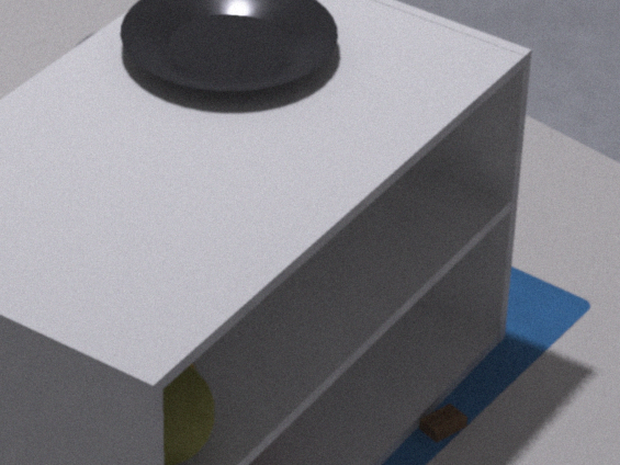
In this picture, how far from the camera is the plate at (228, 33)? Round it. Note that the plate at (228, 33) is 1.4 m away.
1.4 m
